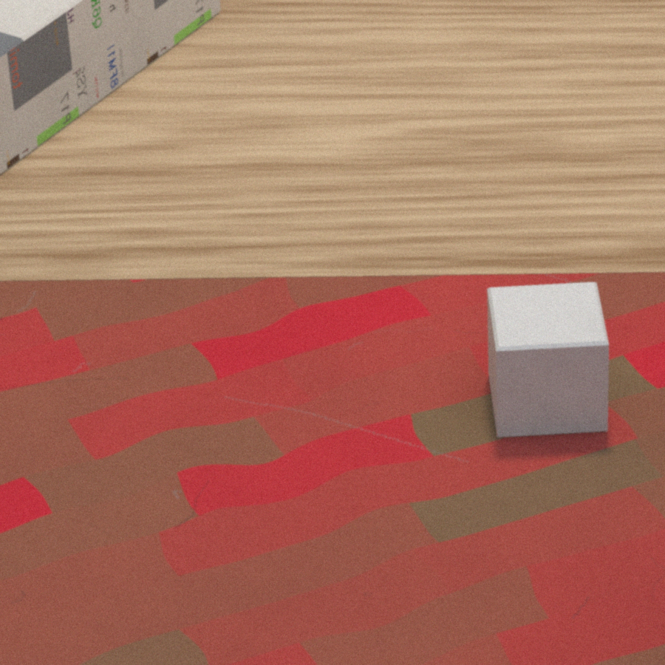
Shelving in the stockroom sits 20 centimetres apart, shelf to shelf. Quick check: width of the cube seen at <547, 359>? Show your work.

Depth ≈ 71.4 cm
Edges: (488, 362), (608, 356)
Apparent size = √((608 − 488)² + (362 − 356)²) = 120 px
Focal length ≈ 2860 px
True size = depth × apparent size / focal length = 71.4 × 120 / 2860 = 3.0 cm
